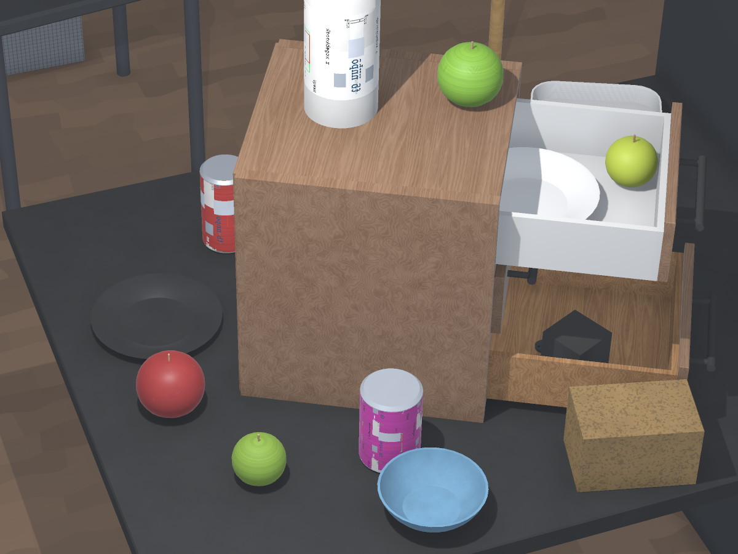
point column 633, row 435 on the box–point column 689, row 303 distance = 0.8 feet
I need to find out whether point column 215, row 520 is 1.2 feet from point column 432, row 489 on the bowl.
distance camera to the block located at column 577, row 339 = 8.4 feet
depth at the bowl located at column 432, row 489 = 8.1 feet
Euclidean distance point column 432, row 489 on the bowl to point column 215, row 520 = 0.8 feet
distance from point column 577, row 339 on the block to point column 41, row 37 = 6.8 feet
